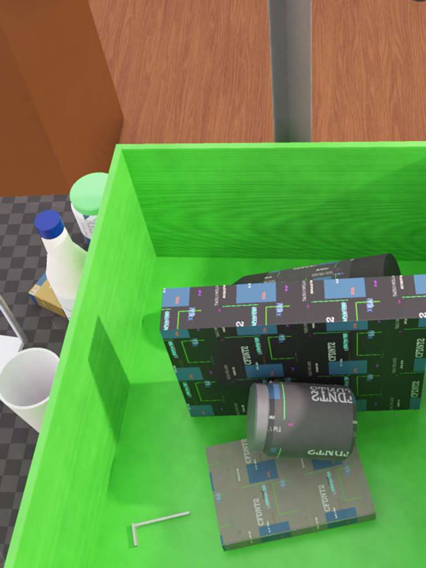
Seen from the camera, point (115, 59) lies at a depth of 2.843 meters.
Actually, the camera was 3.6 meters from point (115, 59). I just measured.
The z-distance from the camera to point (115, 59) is 3.6 meters.
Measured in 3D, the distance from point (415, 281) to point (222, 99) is 2.412 meters.
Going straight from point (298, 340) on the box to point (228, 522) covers 0.283 meters.
